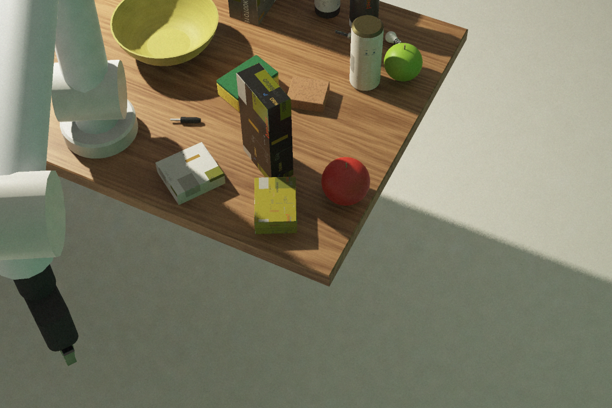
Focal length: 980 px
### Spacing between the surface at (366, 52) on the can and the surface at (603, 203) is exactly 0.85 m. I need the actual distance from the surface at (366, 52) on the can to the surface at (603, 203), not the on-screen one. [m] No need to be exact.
0.85

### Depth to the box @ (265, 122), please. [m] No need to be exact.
1.08

